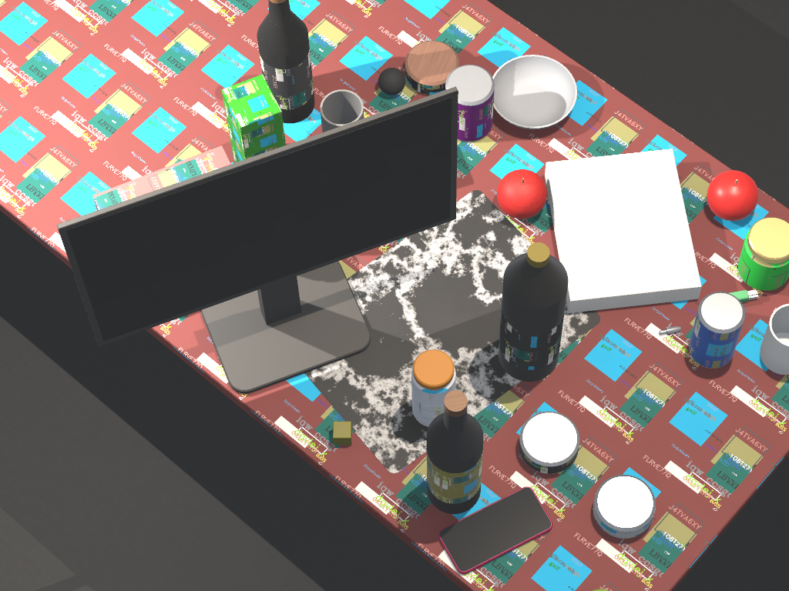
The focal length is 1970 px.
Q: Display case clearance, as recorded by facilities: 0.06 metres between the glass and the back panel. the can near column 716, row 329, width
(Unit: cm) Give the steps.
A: Depth ≈ 277.5 cm
Opposite edges: (694, 323), (738, 336)
Size in the image = sqrt((738 - 694)^2 + (336 - 323)^2) = 46 px
Physical size = depth * size in the image / focal length = 277.5 * 46 / 1970 = 6.5 cm
